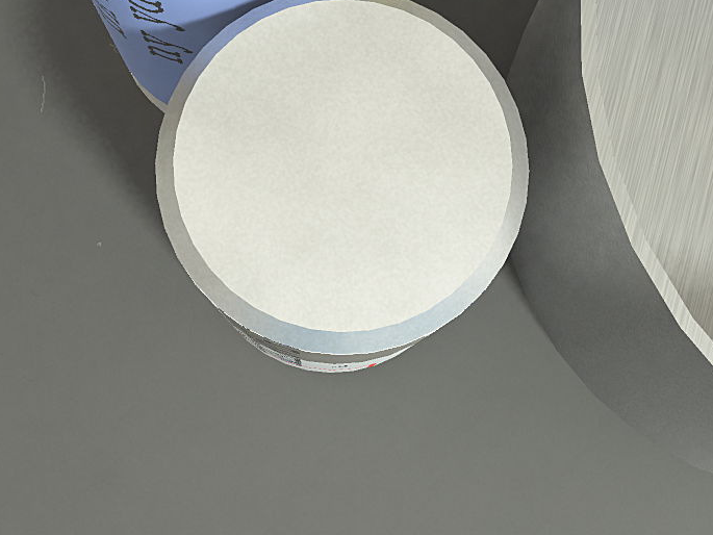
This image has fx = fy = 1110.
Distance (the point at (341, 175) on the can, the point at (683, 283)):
15 centimeters.
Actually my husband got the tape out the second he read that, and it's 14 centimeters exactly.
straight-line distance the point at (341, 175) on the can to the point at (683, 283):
14 centimeters.
